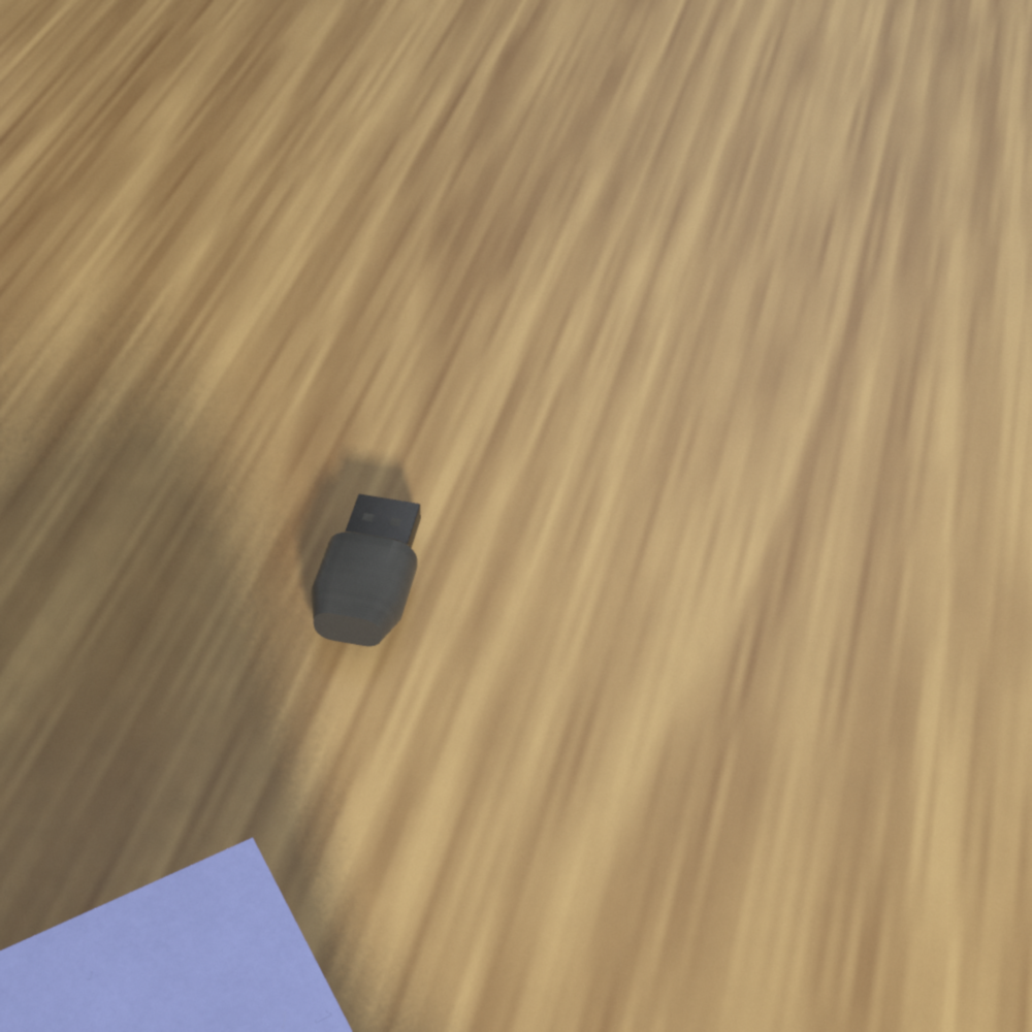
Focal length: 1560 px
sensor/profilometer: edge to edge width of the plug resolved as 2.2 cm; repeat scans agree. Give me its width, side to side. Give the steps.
Real size: about 2.2 cm (from the question)
So the width is 2.2 cm.
